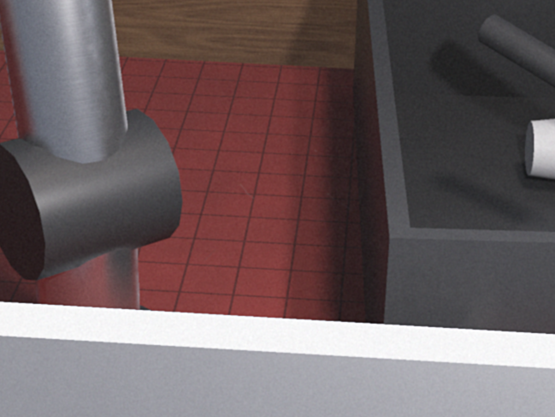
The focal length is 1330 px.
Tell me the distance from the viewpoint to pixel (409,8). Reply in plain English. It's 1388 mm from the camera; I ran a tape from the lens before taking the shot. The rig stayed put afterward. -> The camera is 1388 mm from pixel (409,8).
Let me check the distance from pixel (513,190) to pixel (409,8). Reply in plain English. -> 255 mm
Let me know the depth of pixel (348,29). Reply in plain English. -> It's 1598 mm away.
